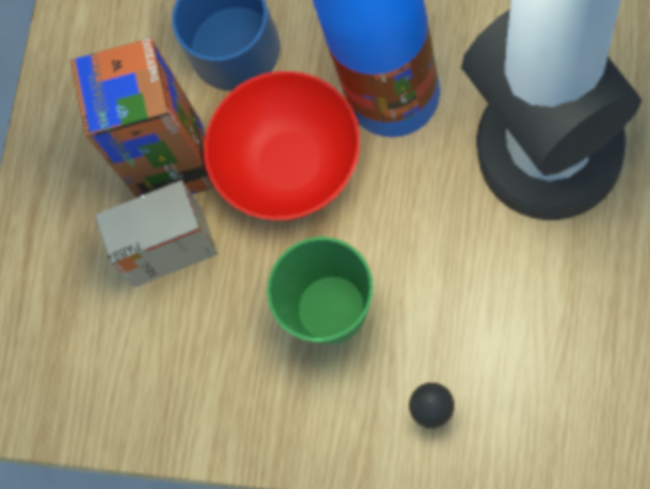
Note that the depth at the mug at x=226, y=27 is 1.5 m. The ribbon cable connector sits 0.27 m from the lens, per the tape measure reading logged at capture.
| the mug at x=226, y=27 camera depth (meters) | 1.5 |
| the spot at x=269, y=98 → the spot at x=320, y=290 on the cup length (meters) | 0.19 |
